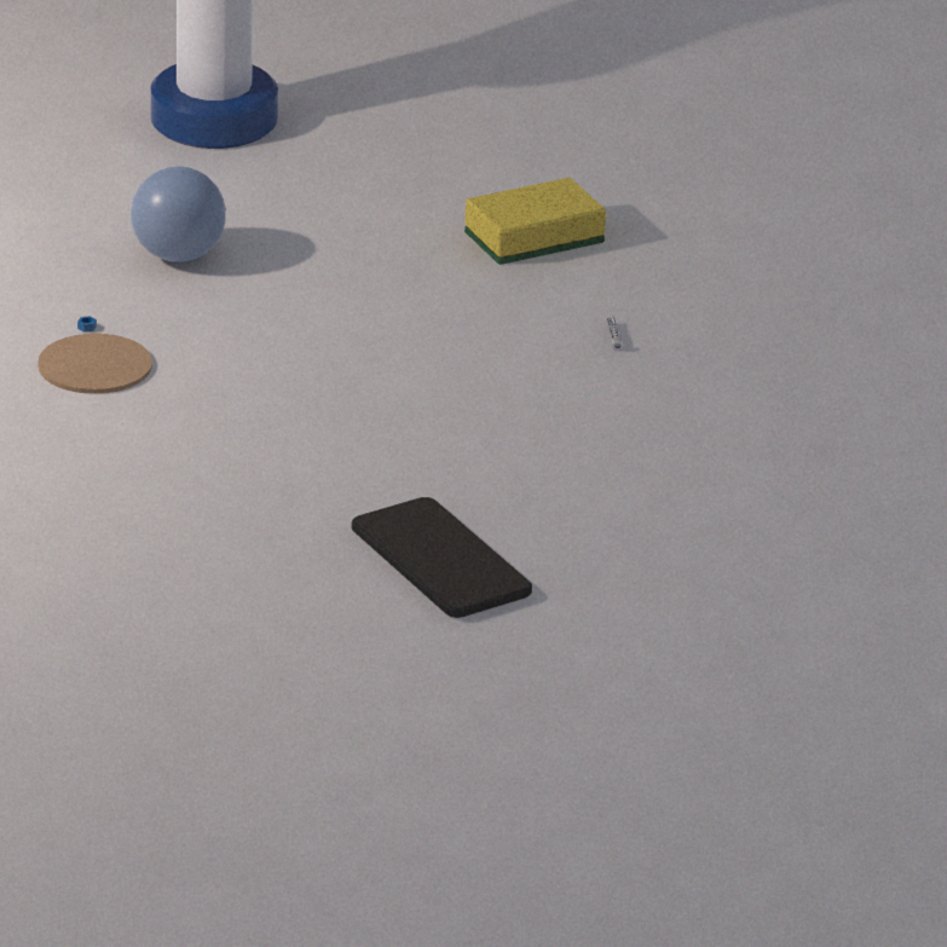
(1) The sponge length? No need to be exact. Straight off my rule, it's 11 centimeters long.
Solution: 11 centimeters
